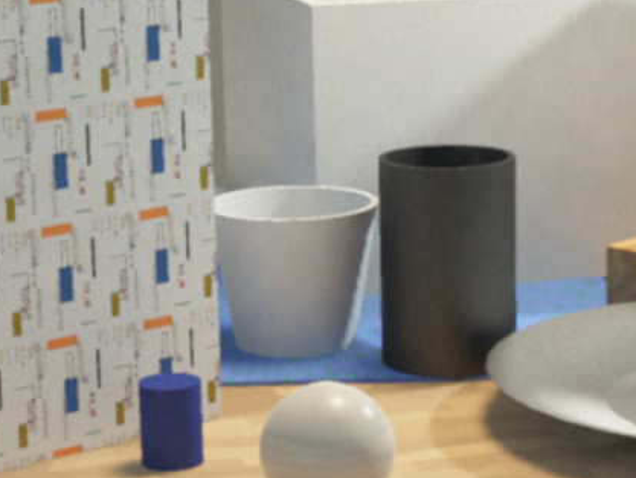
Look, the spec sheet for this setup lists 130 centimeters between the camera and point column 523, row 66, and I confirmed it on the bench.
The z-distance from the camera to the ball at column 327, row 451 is 91 centimeters.
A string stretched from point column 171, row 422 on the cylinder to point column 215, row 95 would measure 381 centimeters.
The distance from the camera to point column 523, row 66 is 130 centimeters.
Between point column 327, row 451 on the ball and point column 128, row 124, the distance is 20 centimeters.
